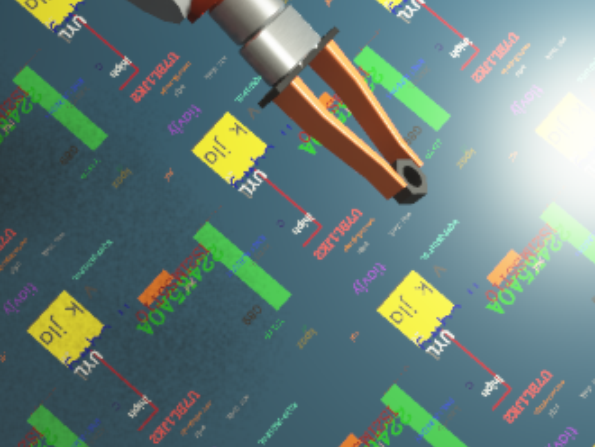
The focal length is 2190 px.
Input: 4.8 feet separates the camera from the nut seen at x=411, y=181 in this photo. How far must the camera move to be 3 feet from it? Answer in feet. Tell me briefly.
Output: It works out to 1.8 feet.
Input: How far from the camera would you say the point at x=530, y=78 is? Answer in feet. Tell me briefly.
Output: The camera depth at the point at x=530, y=78 is 5.4 feet.
